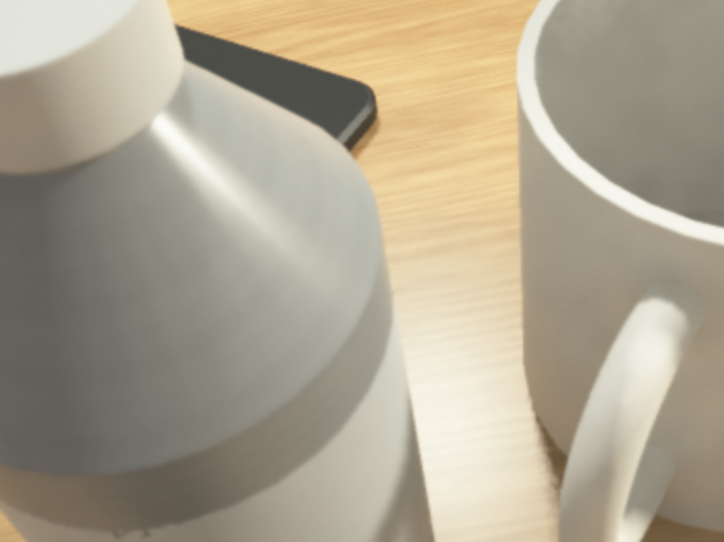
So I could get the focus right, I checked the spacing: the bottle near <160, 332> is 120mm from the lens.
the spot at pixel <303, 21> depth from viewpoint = 346mm
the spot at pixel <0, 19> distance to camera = 109mm
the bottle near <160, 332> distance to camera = 120mm
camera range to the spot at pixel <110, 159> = 116mm
